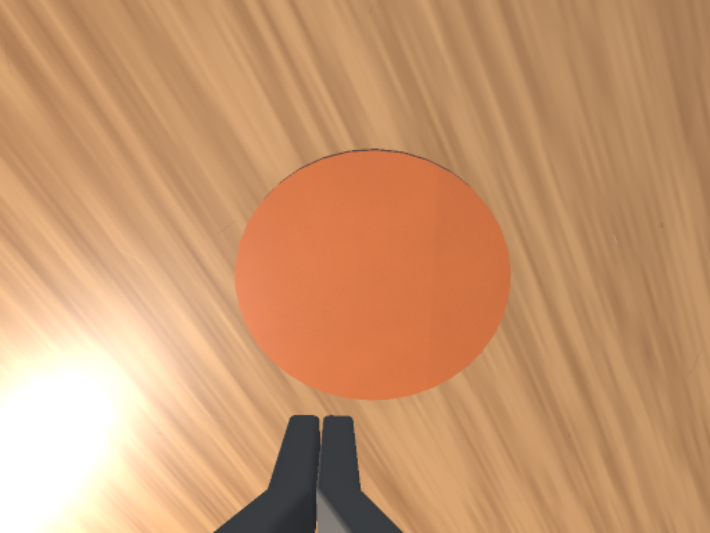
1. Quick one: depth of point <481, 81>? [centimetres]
14.4
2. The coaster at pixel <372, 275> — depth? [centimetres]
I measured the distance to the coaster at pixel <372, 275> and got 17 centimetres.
17
